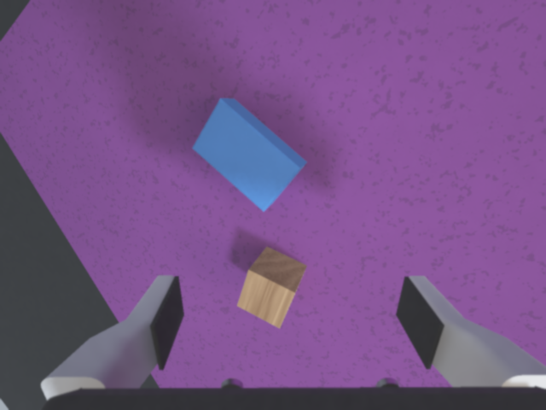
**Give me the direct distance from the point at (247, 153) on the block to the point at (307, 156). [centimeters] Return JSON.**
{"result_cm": 3.8}

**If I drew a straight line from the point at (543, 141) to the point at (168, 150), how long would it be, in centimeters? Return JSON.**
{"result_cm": 22.5}

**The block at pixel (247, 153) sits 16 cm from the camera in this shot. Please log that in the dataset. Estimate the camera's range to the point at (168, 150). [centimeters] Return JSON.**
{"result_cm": 20.2}

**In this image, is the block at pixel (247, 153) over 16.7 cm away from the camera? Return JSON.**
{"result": false}

